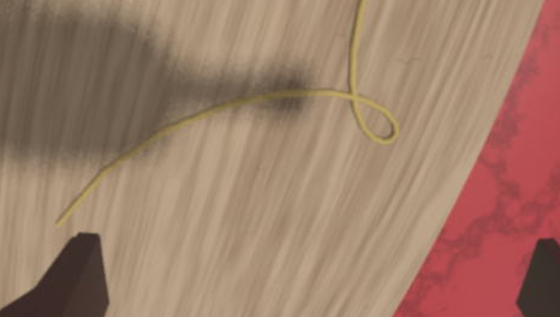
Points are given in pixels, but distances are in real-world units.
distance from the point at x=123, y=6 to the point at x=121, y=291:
0.159 m
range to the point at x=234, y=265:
0.275 m
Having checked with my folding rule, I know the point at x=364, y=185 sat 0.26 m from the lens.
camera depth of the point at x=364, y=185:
0.26 m
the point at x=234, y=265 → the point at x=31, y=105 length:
0.136 m
